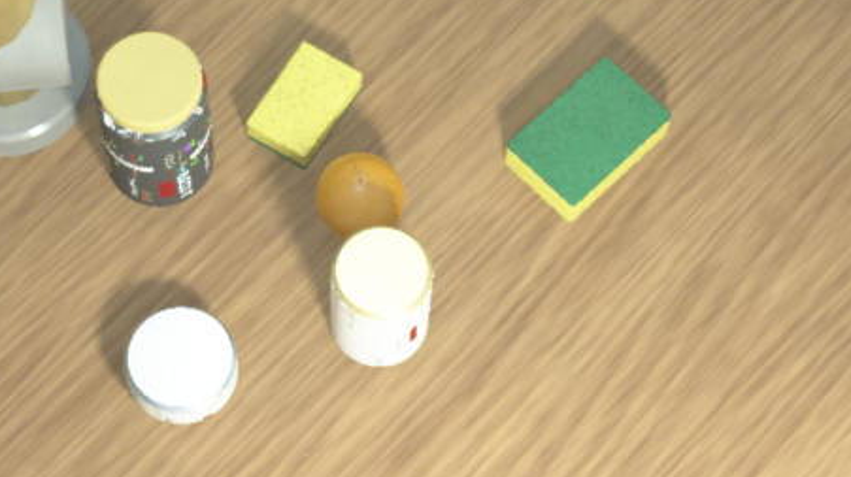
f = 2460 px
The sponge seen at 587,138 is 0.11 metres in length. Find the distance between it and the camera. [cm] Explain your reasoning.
Actual size ≈ 11.0 cm, as given
Endpoints: (532, 188), (642, 87)
Size in pixels = sqrt((642 - 532)^2 + (188 - 87)^2) = 149 px
Distance = focal length * actual size / size in pixels = 2460 * 11.0 / 149 = 181.6 cm
